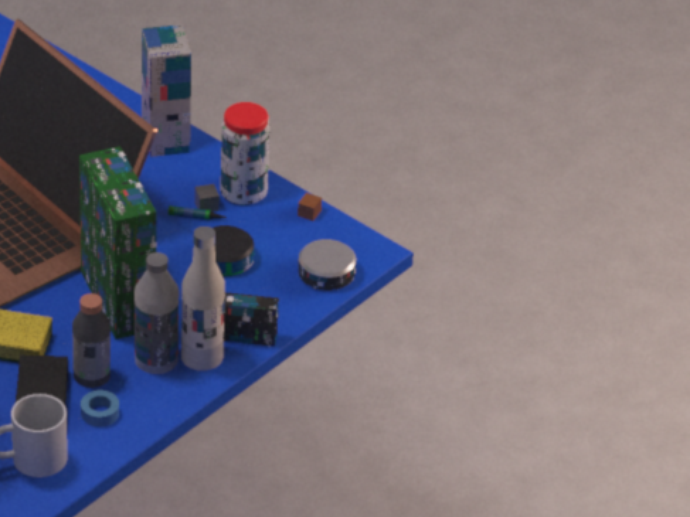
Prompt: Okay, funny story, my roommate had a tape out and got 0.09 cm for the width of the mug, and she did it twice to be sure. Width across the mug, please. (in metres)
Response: I think there's been a mix-up: it looks like 0.09 metres, not 0.09 cm.

